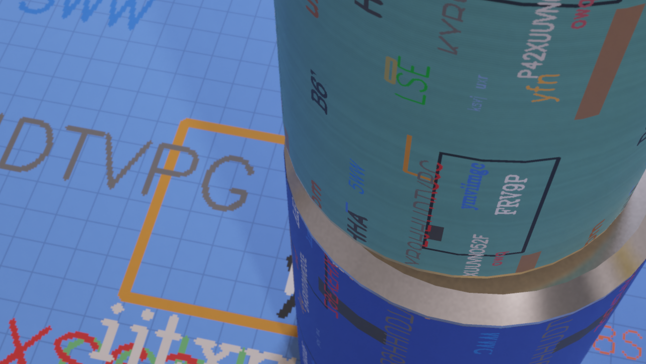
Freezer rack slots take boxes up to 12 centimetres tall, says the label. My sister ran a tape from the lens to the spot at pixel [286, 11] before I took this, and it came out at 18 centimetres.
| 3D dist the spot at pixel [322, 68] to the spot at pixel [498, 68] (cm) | 4 |
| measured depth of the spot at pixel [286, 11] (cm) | 18 |
